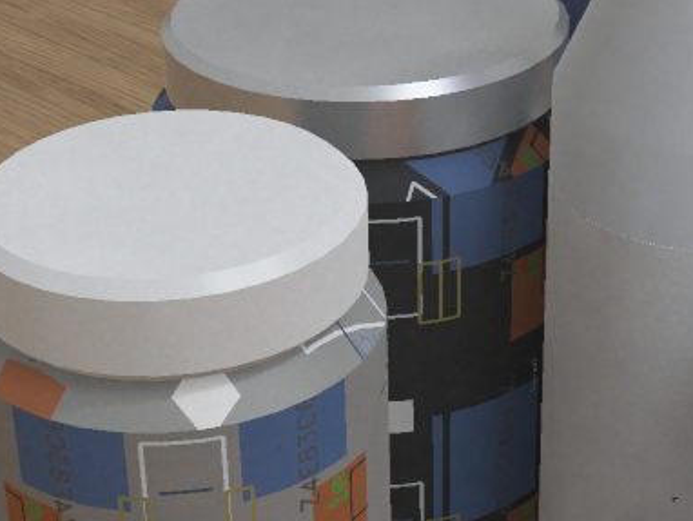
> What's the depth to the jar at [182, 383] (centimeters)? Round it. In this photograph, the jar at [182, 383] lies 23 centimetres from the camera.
It's 23 centimetres, as stated.
